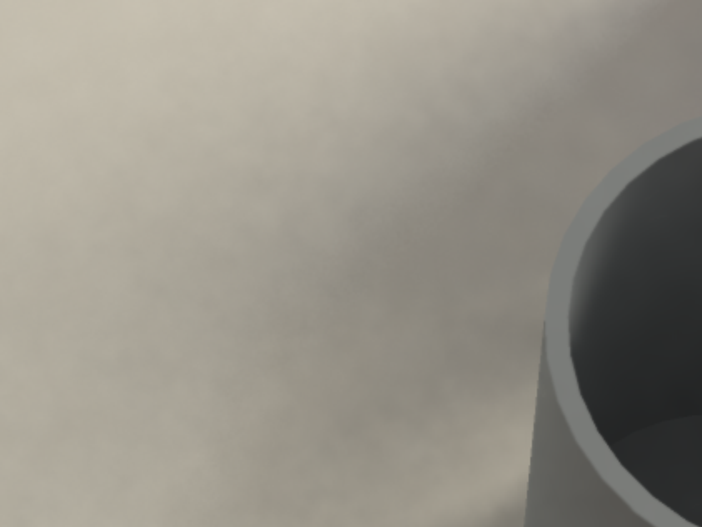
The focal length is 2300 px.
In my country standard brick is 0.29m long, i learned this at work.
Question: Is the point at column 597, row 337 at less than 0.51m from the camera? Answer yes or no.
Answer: yes

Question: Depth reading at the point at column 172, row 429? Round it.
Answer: 0.4m

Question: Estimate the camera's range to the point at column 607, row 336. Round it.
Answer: 0.34m

